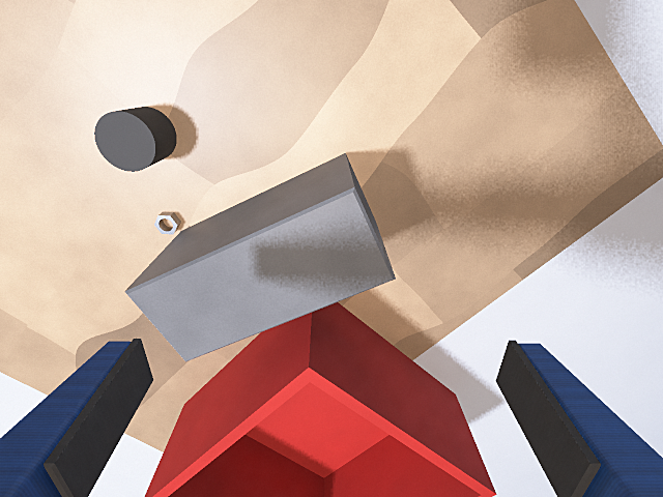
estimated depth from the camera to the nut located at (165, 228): 23 cm
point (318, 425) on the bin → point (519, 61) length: 31 cm
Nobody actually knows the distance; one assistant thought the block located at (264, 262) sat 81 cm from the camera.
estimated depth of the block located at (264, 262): 16 cm
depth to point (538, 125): 21 cm
